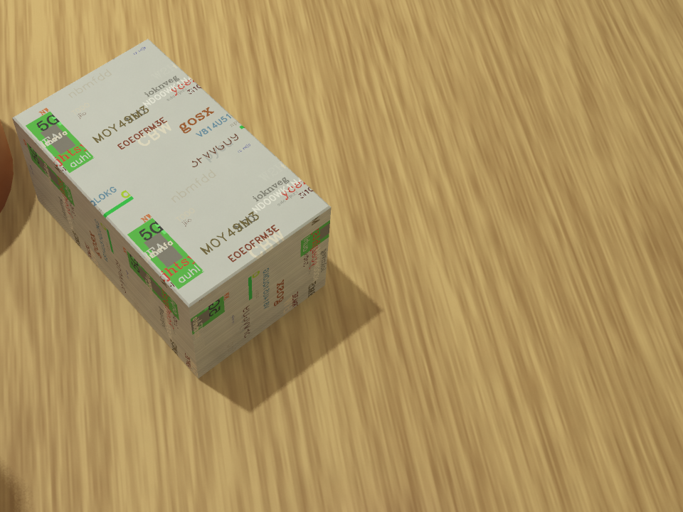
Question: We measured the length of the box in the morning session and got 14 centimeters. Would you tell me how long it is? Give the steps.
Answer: Real size ≈ 14.0 cm, as given
No estimate is needed, so the answer is 14.0 cm.
